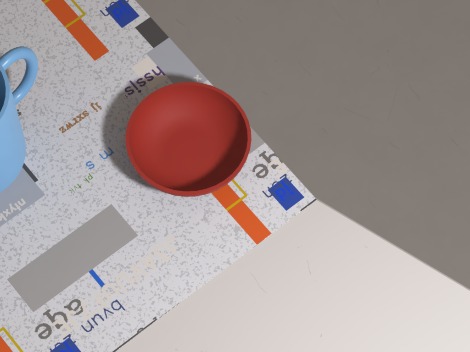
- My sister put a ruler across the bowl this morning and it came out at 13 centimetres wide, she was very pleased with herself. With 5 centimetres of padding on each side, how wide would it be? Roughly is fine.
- 23 centimetres.
